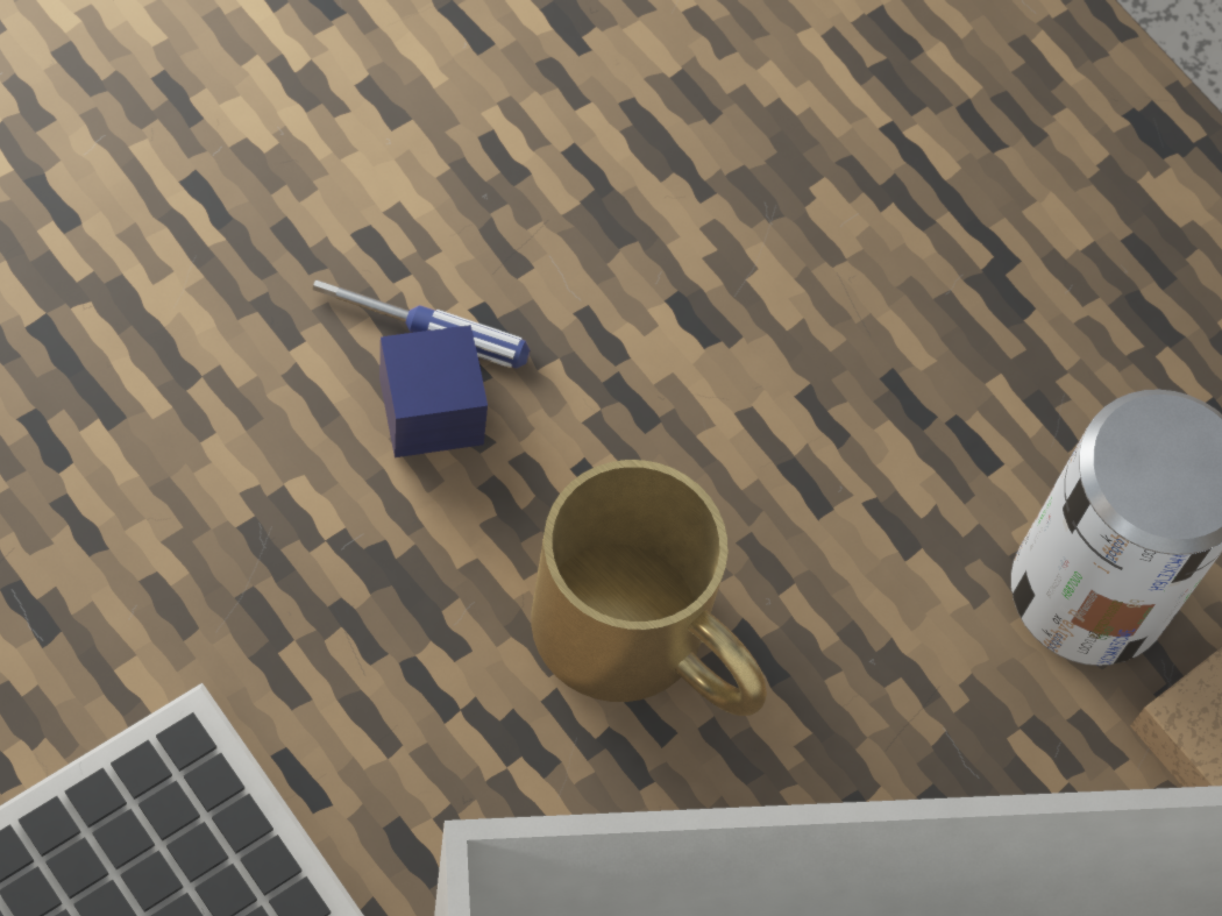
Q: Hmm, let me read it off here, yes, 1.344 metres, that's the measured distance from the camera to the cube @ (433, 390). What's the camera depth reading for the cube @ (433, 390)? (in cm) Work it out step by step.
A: Distance ~ 134.4 cm (your figure)
There's nothing to calculate: the depth is 134.4 cm.
